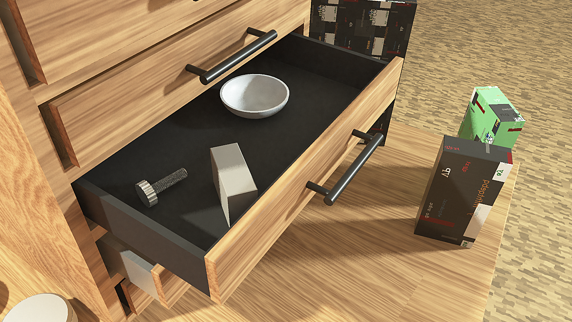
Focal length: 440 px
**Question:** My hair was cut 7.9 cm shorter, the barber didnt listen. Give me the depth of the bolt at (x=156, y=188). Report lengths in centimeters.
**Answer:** 47.1cm

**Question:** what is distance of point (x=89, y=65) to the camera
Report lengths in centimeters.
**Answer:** 37.3cm

